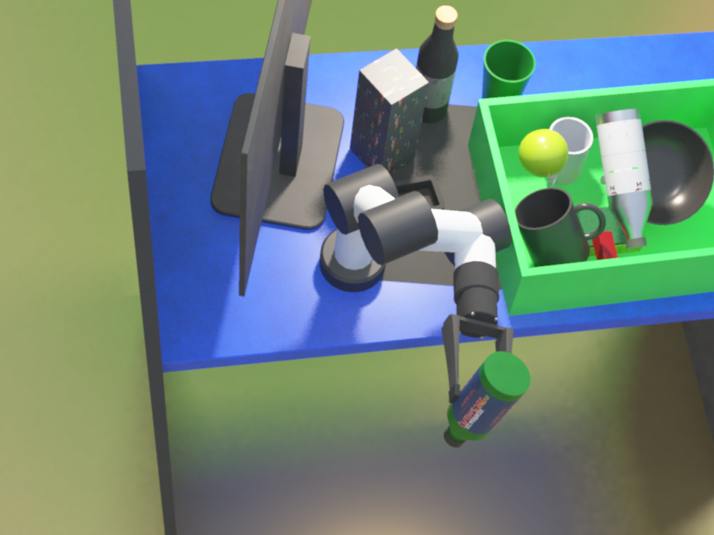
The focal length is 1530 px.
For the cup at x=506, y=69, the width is 0.08 meters.
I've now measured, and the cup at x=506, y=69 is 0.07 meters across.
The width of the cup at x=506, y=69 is 0.07 meters.
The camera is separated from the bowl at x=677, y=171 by 2.01 meters.
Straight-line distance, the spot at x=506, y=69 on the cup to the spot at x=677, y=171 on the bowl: 0.27 meters.
